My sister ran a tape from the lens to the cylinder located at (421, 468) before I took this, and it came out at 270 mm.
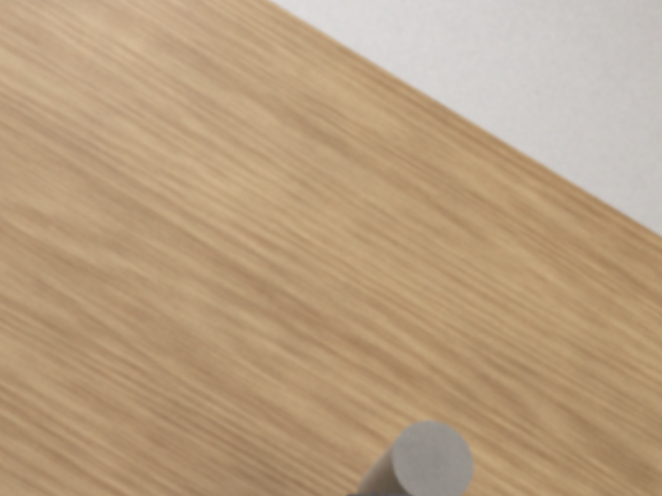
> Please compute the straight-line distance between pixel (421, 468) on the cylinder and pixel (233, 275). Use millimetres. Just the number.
117
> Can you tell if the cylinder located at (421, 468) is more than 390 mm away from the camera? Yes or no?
No
